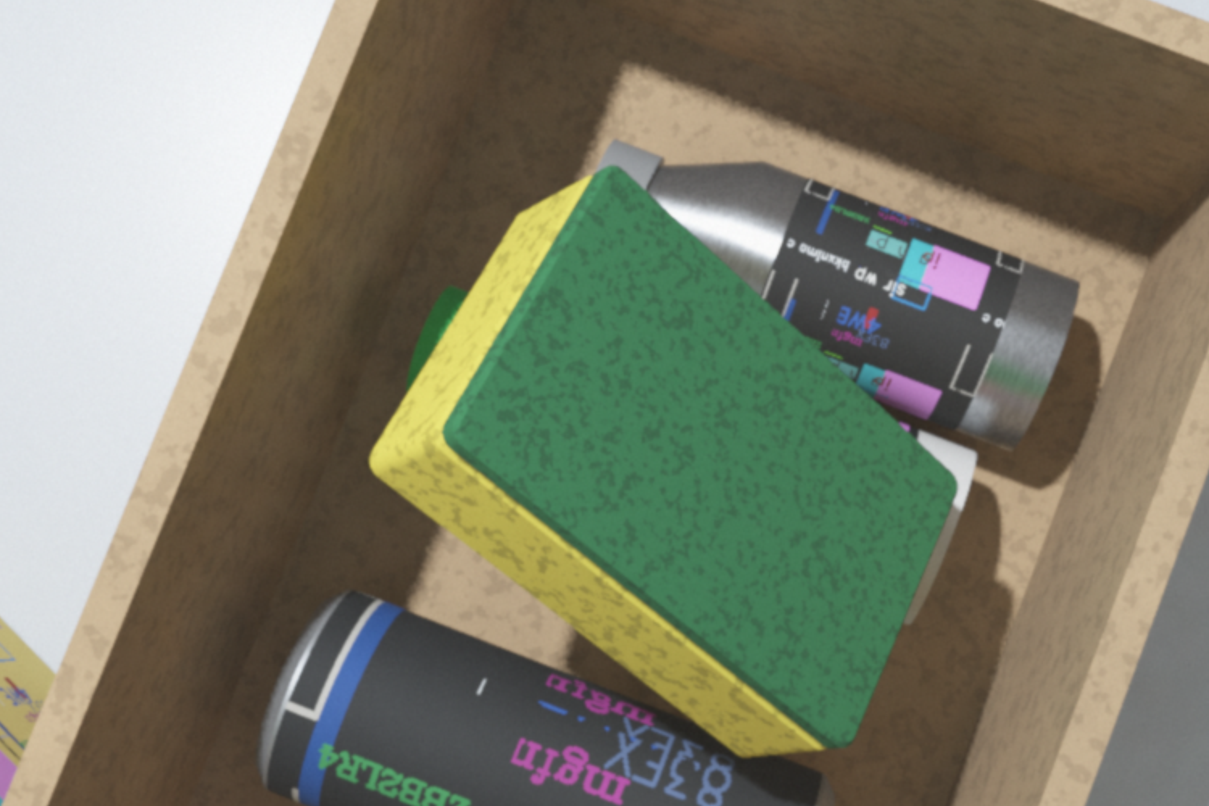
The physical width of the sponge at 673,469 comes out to 8 cm.
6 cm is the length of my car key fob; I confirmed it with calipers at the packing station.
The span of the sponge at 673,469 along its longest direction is 11 cm.
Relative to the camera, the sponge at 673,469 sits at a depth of 37 cm.
